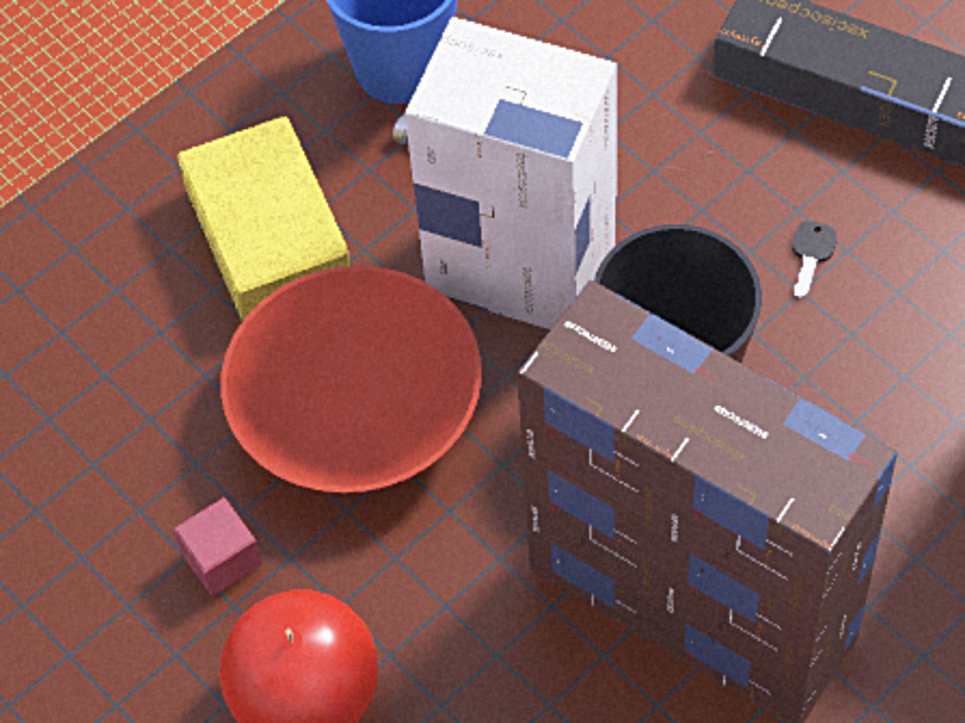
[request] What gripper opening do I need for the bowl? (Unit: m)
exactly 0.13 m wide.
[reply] 0.13 m
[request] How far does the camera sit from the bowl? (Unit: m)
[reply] approx. 1.26 m
